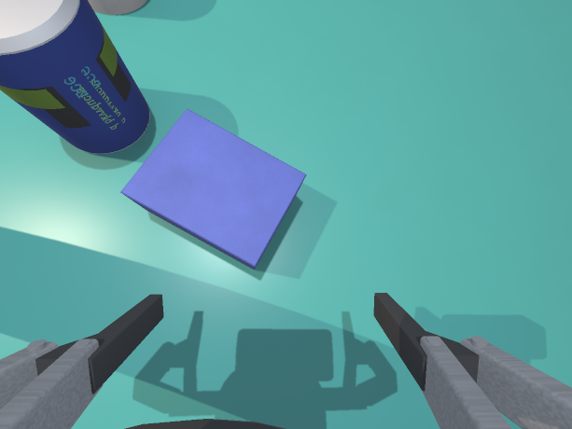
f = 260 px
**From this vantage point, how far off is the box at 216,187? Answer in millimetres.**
I'd say 183 mm.

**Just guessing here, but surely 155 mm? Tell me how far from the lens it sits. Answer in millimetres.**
Looks like 183 mm.

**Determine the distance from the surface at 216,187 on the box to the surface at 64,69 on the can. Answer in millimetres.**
105 mm or so.

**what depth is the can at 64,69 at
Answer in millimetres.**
Depth: 148 mm.

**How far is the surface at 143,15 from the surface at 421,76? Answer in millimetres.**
My estimate is 310 mm.

